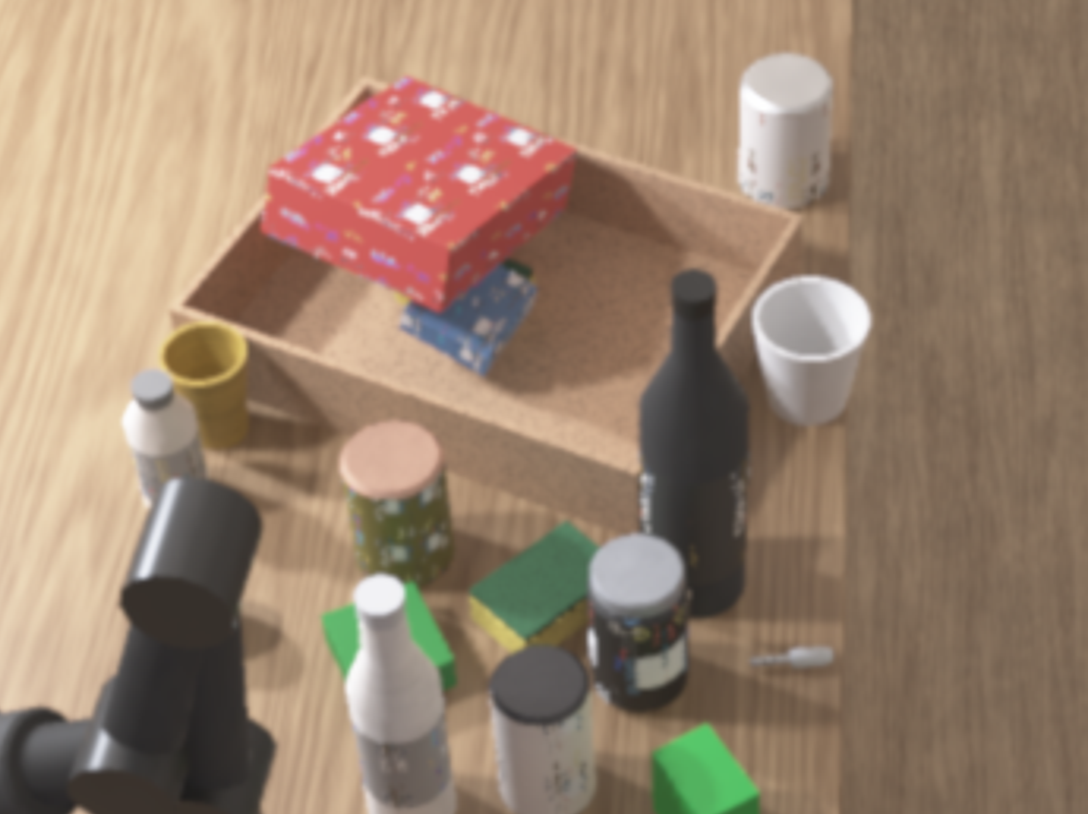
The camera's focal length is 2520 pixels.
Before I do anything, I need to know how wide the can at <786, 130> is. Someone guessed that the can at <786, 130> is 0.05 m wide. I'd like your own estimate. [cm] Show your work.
Depth ≈ 204.7 cm
Edges: (742, 130), (827, 130)
Size in pixels = 827 - 742 = 85 px
Real size = depth × size in pixels / focal length = 204.7 × 85 / 2520 = 6.9 cm
